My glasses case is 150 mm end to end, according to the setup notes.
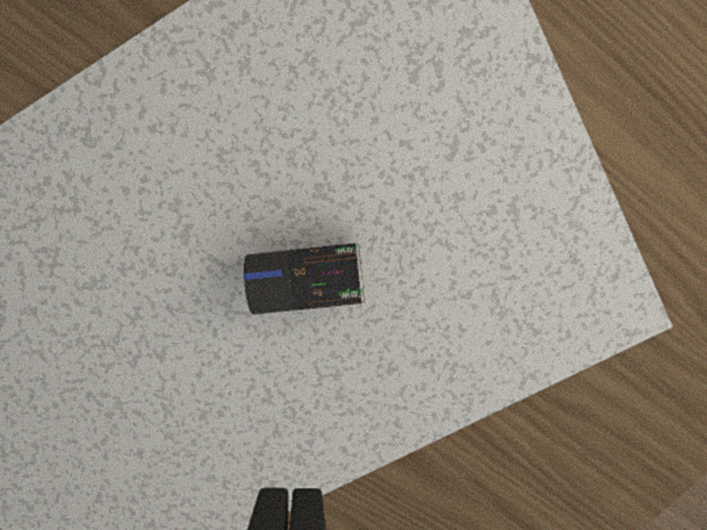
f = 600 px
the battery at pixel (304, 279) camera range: 304 mm
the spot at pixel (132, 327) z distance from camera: 345 mm
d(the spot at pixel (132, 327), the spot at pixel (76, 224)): 67 mm
